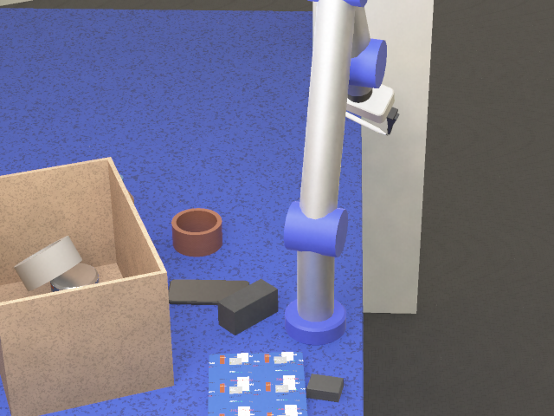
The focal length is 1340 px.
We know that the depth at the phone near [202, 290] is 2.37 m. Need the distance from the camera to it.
2.37 m.
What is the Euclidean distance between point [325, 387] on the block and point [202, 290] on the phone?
~0.35 m.
